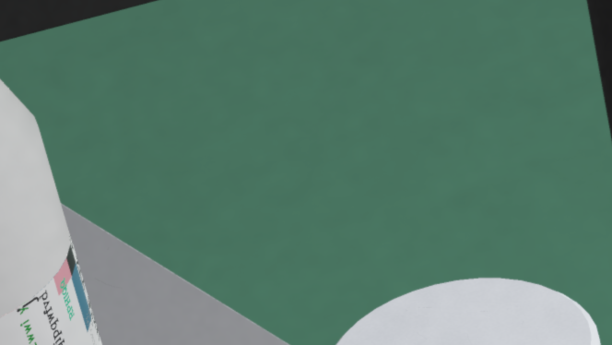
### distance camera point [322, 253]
247.7 cm

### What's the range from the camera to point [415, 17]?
283.2 cm

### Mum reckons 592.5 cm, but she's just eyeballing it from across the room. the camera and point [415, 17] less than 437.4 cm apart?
Yes

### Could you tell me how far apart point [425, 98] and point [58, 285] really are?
192.9 cm

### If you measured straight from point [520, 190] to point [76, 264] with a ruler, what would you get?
173.9 cm

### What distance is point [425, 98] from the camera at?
268.3 cm

